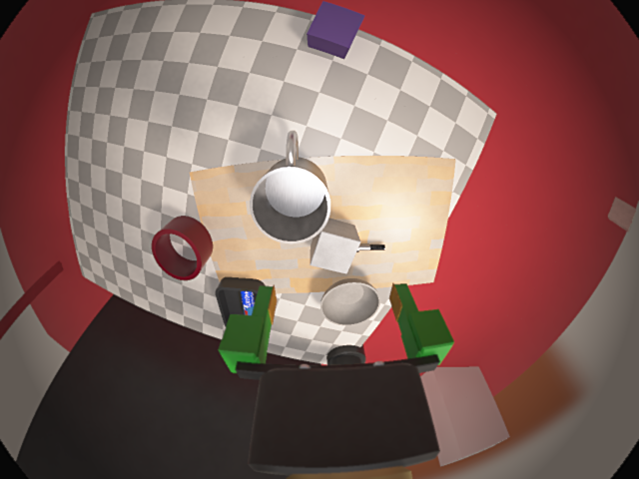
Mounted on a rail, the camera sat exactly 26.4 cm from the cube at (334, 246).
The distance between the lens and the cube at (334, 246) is 26.4 cm.
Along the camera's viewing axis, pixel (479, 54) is 64.6 cm out.
